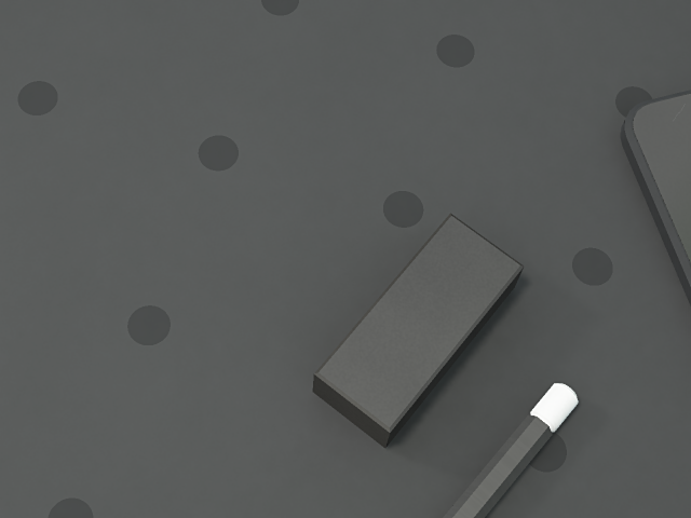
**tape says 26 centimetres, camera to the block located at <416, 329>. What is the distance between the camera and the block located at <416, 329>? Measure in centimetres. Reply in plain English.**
The block located at <416, 329> is at a depth of 26 centimetres.

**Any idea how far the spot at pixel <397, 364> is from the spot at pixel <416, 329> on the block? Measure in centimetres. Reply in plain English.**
The direct distance between the spot at pixel <416, 329> on the block and the spot at pixel <397, 364> works out to 0.8 centimetres.

